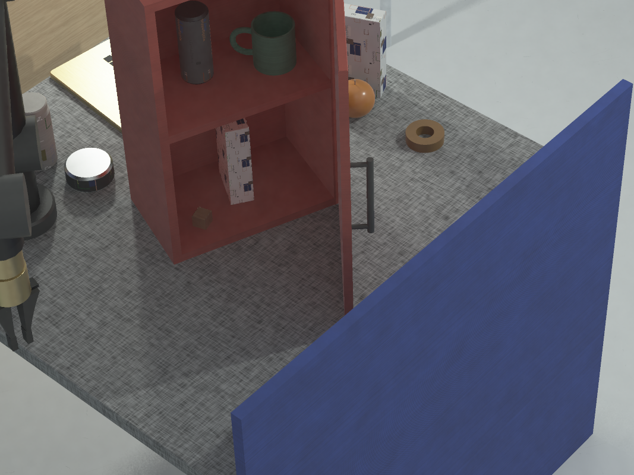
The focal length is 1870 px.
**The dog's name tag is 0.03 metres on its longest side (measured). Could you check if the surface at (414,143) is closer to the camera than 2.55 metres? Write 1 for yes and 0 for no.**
0

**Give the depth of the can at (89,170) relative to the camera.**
3.23 metres

